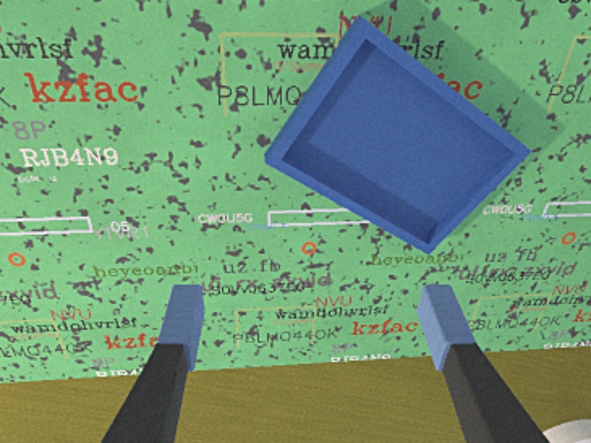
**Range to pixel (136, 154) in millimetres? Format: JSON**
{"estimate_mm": 230}

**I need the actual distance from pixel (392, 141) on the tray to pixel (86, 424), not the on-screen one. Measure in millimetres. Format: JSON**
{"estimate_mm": 313}

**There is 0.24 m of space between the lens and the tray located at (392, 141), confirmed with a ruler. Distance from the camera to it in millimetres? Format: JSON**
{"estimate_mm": 240}

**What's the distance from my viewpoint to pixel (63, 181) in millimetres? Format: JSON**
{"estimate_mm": 234}

